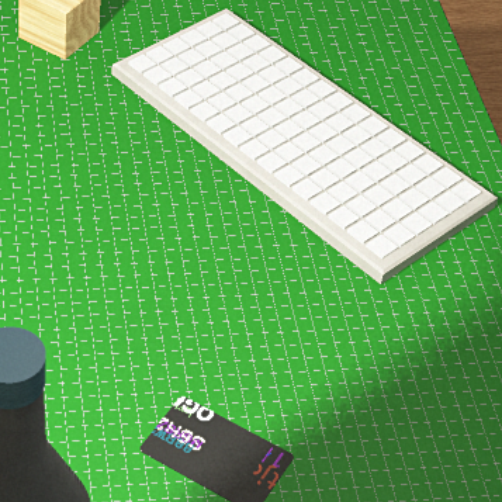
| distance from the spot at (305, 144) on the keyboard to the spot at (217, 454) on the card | 30 centimetres. |
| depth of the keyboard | 114 centimetres. |
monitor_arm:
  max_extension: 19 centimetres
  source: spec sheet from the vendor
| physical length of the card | 8 centimetres. |
